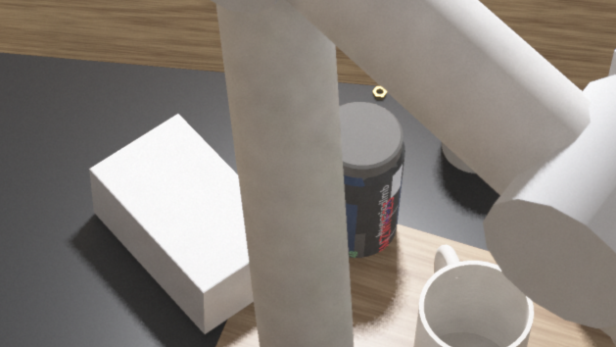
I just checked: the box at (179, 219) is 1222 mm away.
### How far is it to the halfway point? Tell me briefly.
That would be 611 mm.

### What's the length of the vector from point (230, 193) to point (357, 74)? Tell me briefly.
It comes to 448 mm.

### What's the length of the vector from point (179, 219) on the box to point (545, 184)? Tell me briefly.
It comes to 524 mm.

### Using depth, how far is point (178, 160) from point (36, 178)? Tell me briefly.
I get 106 mm.

